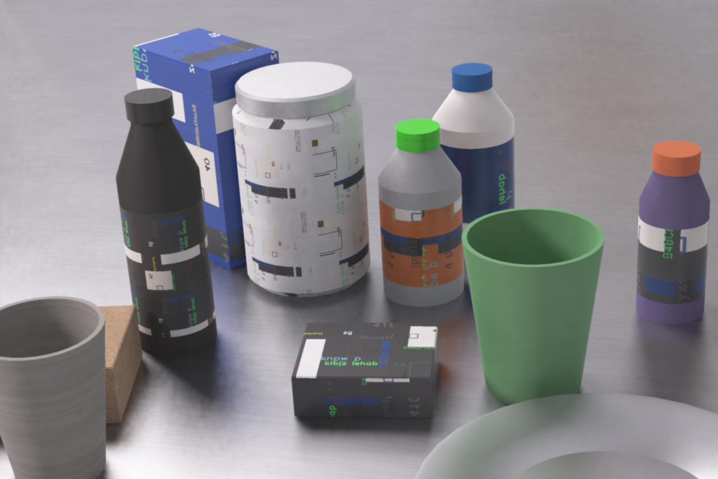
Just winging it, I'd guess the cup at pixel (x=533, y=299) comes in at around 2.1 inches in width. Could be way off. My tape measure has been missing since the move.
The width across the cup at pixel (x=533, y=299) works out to 2.8 inches.
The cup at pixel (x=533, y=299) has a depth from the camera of 31.5 inches.
